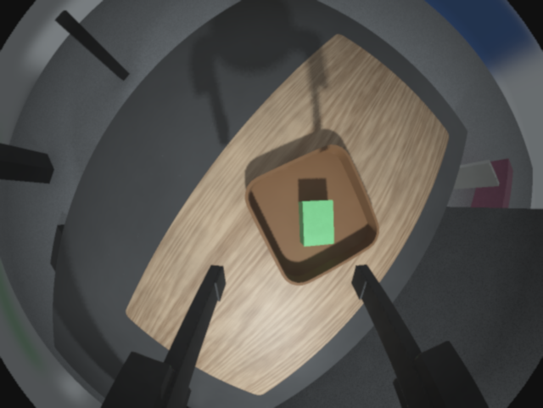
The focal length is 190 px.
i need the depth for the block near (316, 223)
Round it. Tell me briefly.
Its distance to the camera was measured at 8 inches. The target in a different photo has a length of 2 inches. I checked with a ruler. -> Using the given value, 8 inches.
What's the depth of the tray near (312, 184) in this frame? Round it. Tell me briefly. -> It's 9 inches away.
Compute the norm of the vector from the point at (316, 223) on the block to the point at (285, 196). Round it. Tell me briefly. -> Straight line: 2 inches.
